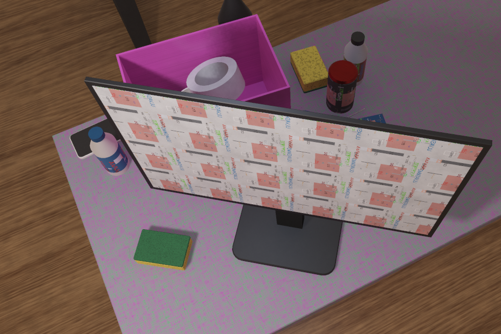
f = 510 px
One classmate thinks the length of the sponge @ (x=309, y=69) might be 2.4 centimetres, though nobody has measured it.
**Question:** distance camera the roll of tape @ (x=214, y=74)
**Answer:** 111.3 centimetres.

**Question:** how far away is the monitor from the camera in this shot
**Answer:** 82.7 centimetres.

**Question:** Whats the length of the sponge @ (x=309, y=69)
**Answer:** 11 centimetres.

